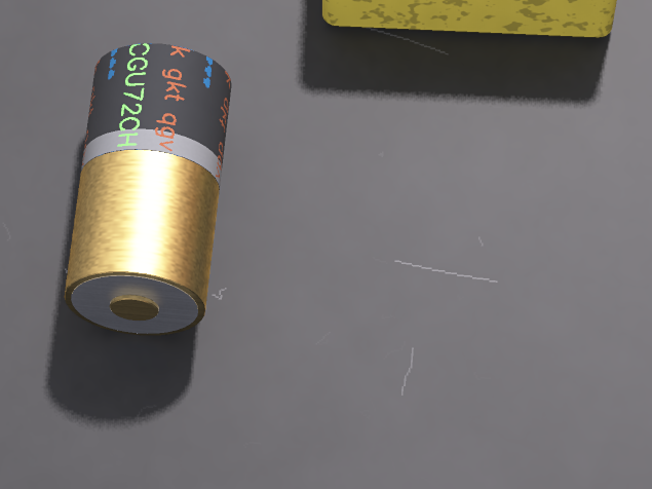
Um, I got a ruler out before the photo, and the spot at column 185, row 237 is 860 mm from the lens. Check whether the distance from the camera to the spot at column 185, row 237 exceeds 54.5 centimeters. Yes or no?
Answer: Yes
